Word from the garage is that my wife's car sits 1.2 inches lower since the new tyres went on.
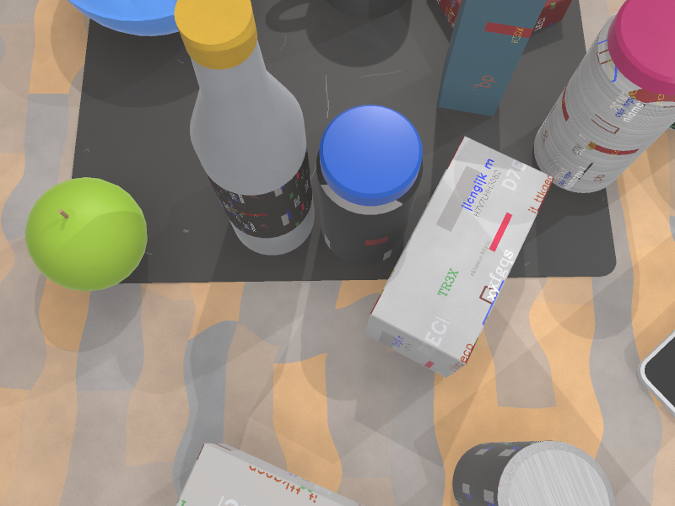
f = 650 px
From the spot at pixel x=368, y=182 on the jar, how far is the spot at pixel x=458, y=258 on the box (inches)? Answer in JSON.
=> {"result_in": 3.2}
